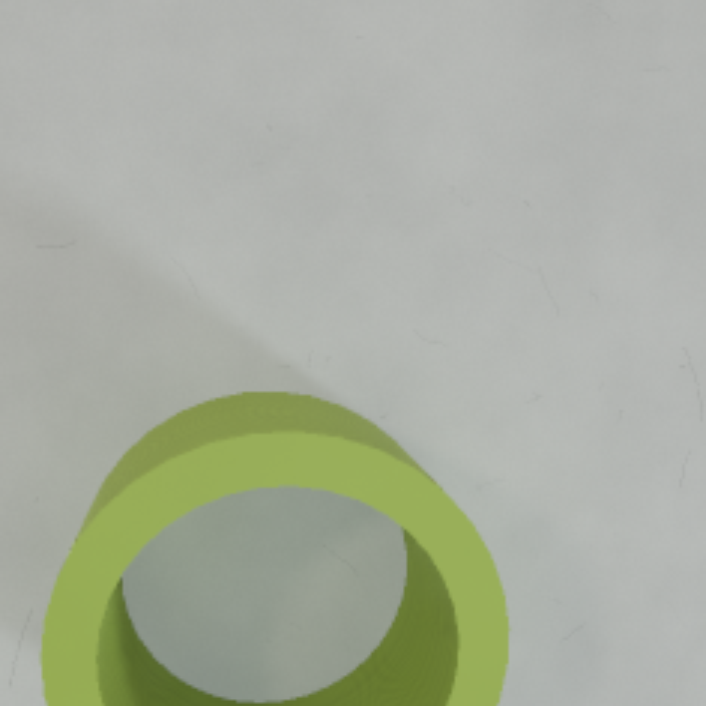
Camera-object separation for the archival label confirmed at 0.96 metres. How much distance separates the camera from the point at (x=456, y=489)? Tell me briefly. 0.218 metres or so.
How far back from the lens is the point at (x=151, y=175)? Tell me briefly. I'd estimate 0.195 metres.
